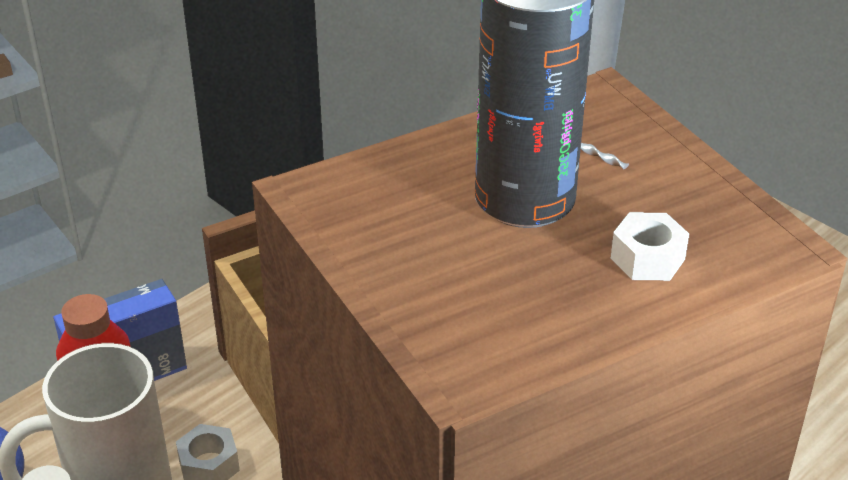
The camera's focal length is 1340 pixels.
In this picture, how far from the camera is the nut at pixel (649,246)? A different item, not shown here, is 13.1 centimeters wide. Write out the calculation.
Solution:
Actual span: about 3.6 cm
Edges: (612, 246), (686, 246)
Span in the image = 686 - 612 = 74 px
Depth = focal length * actual span / span in the image = 1340 * 3.6 / 74 = 65.2 cm
